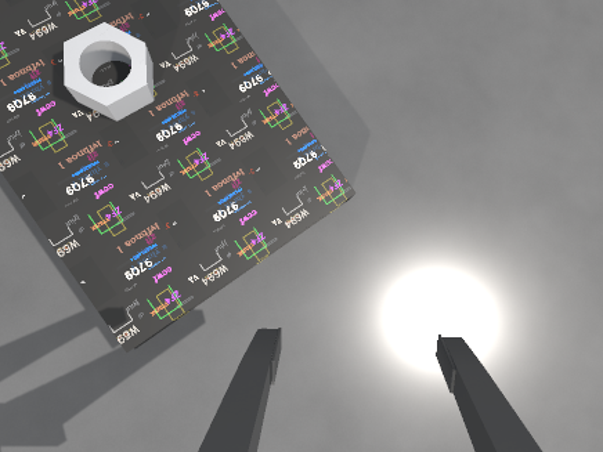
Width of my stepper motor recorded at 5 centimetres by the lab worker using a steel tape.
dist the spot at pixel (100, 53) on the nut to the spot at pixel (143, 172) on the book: 6 centimetres
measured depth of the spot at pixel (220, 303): 27 centimetres
